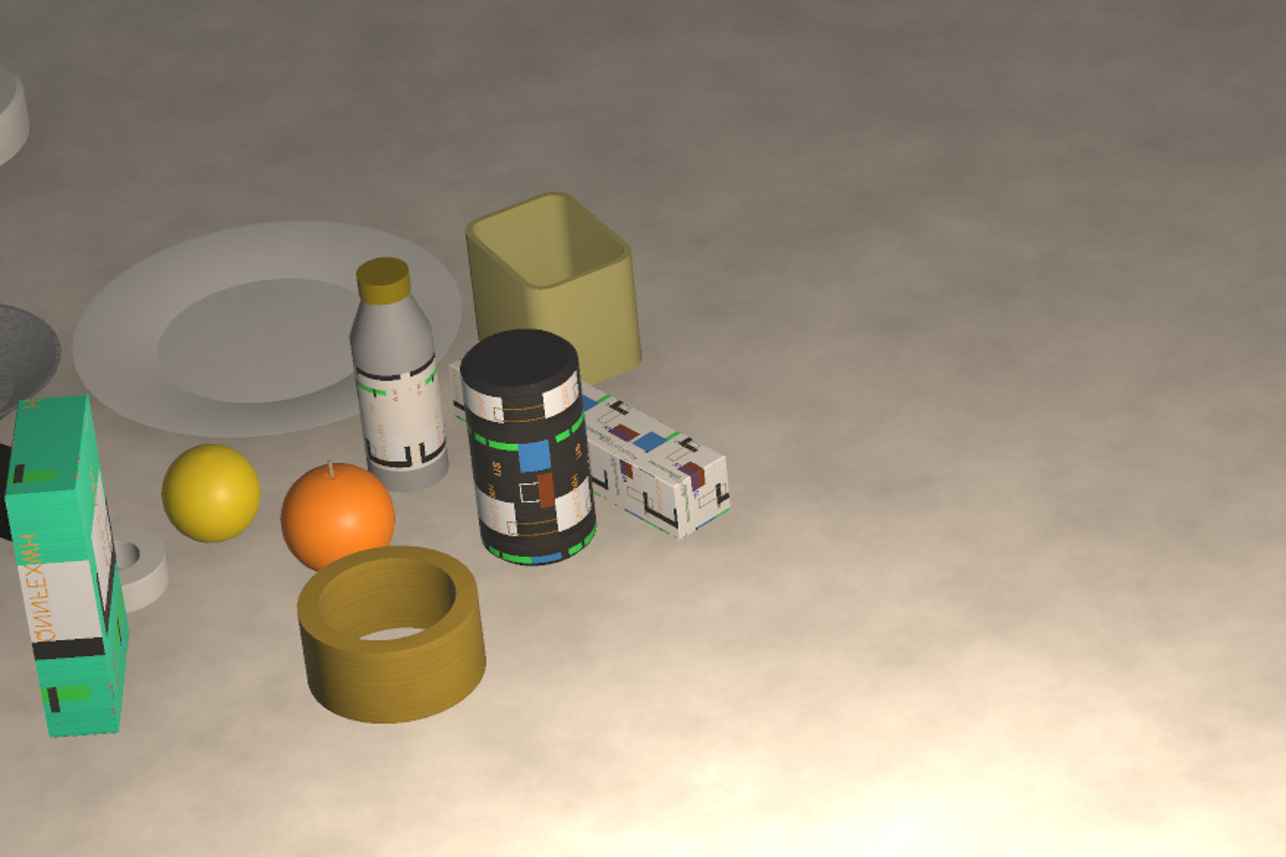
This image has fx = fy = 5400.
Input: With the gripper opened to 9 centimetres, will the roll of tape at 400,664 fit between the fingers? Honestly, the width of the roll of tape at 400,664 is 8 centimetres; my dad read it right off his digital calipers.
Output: yes
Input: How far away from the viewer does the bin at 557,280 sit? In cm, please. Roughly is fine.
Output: The depth is 266 centimetres.
